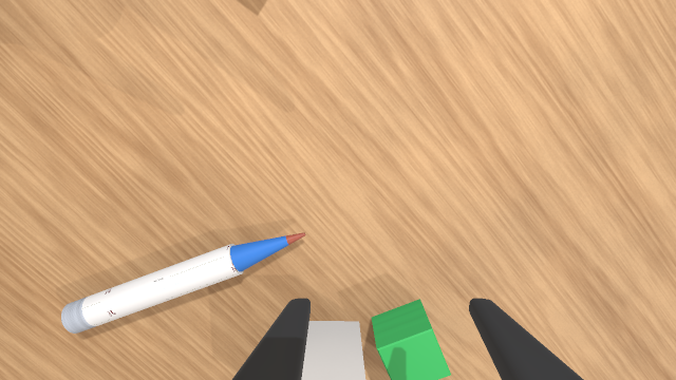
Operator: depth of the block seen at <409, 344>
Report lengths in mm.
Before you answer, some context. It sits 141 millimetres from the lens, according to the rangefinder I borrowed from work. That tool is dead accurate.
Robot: The answer is 141 millimetres.
